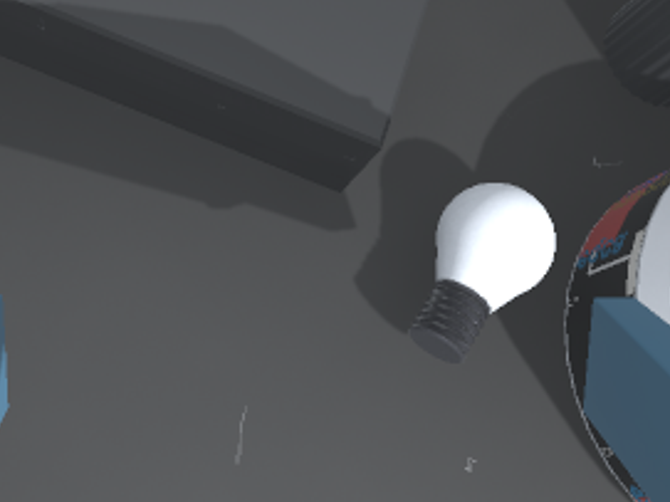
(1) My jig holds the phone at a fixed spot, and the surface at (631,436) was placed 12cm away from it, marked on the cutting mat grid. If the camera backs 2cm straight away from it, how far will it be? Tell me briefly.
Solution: Going by the figure you gave, it's 14cm.
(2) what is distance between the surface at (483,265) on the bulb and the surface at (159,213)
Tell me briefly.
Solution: 5.7cm
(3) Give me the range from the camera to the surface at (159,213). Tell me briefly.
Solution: That's 16.8cm.
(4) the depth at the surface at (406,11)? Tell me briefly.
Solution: It's 16.1cm away.
